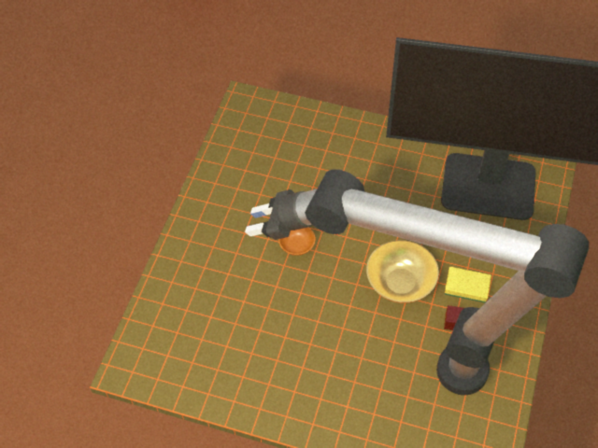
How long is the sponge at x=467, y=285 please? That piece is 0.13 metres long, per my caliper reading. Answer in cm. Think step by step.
True size = 13.0 cm (your figure)
There's nothing to calculate: the length is 13.0 cm.
